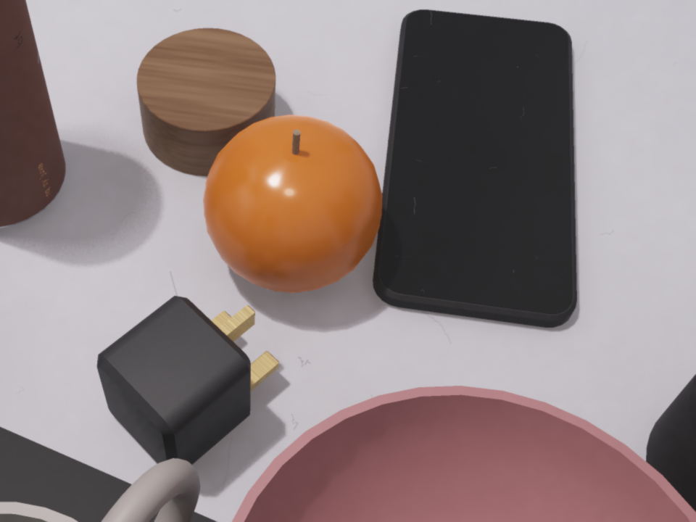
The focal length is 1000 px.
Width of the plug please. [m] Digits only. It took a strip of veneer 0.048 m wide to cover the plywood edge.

0.057

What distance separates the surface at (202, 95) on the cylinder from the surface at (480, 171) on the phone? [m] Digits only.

0.113

